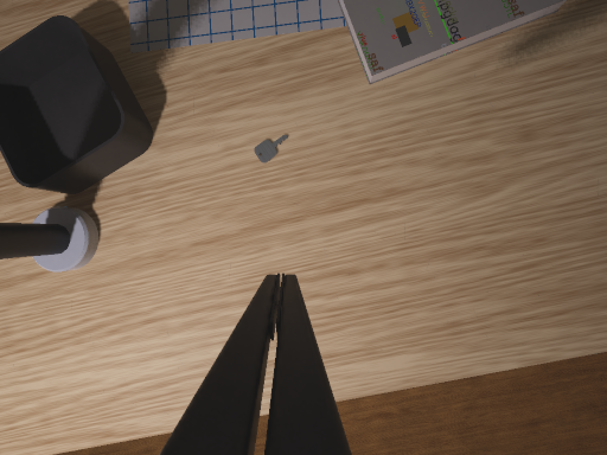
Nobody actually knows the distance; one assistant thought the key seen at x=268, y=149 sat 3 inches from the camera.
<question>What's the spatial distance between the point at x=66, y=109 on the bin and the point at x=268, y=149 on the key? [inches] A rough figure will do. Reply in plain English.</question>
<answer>Roughly 12 inches.</answer>
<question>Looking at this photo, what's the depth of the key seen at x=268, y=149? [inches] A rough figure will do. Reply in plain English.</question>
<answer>15 inches from the camera.</answer>
